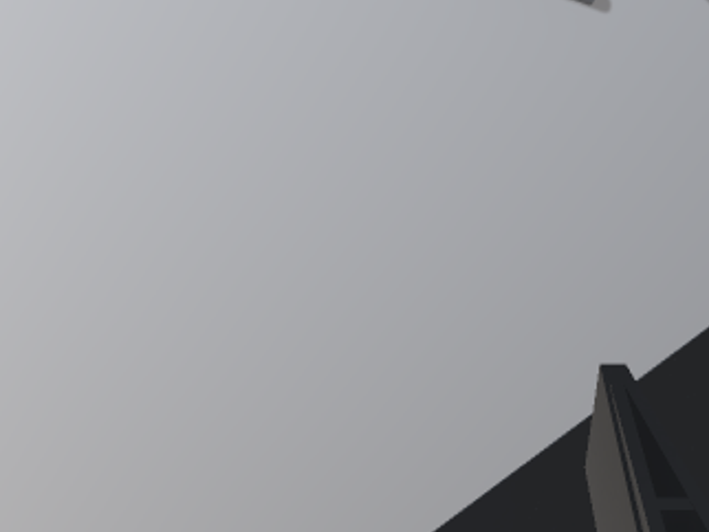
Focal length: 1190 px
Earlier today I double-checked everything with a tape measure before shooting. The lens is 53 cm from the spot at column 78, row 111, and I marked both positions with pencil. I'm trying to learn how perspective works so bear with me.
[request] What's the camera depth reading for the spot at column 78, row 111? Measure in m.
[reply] 0.53 metres
